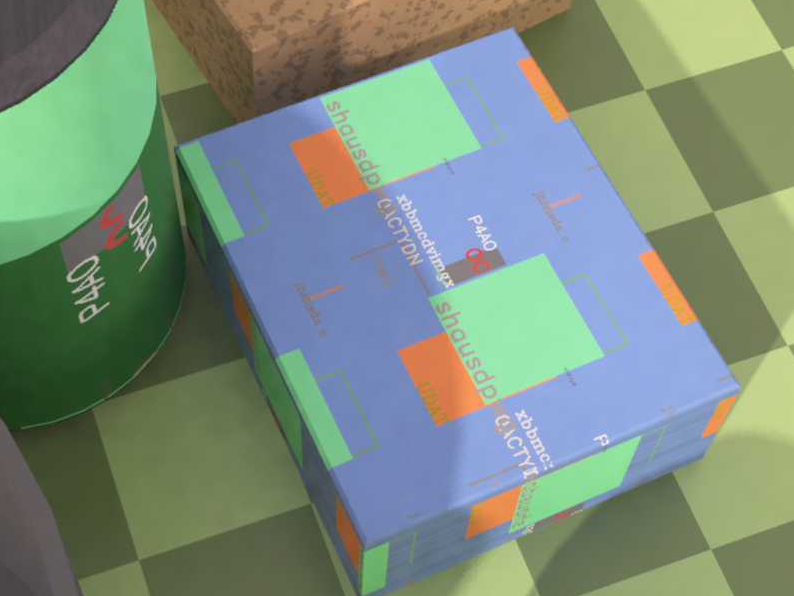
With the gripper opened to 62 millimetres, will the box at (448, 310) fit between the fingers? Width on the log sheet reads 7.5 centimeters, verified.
No.
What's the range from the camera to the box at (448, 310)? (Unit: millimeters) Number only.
263
